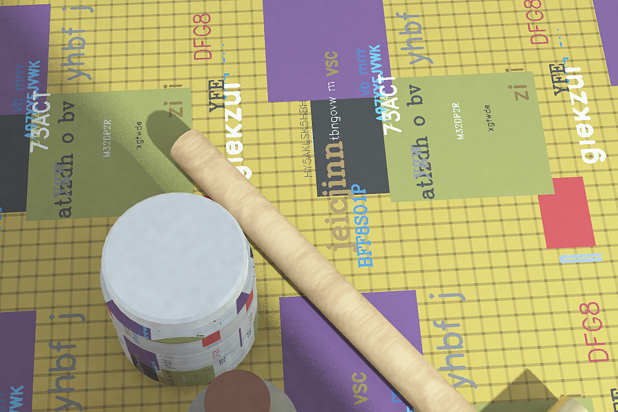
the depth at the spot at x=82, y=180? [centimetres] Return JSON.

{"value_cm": 76.2}

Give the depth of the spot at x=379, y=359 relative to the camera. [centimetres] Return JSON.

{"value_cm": 68.6}

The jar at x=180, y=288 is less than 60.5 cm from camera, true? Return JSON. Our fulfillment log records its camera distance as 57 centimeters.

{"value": true}

